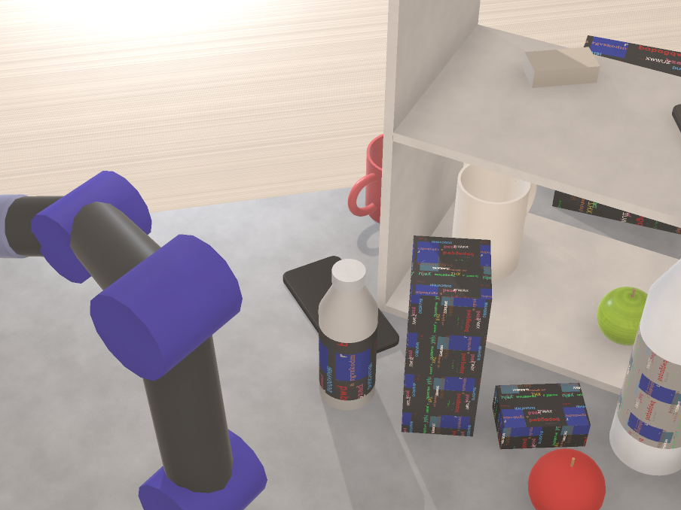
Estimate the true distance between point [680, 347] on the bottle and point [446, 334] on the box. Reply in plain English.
The distance from point [680, 347] on the bottle to point [446, 334] on the box is 19.3 cm.
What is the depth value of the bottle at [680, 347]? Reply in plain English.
The depth of the bottle at [680, 347] is 89.5 cm.
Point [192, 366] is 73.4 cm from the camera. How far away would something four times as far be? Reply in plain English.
It works out to 293.6 cm.
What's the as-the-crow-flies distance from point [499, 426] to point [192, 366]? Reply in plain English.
The 3D distance between point [499, 426] and point [192, 366] comes to 39.2 cm.
